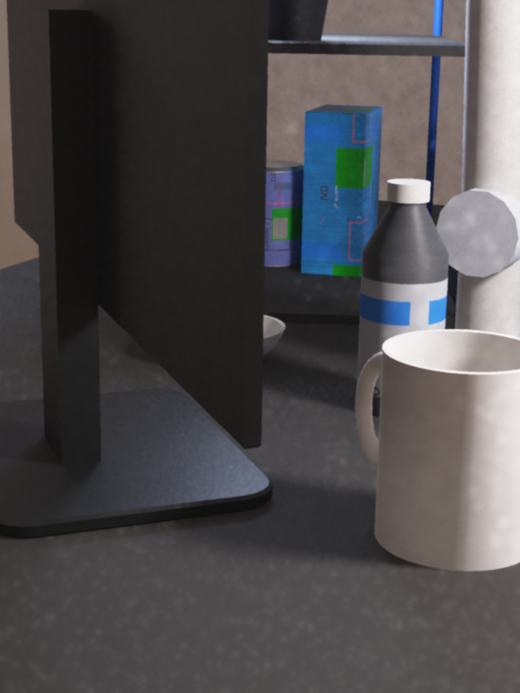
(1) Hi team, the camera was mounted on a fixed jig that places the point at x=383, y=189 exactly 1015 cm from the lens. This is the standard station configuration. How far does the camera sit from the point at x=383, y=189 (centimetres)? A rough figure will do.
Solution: 1015 cm
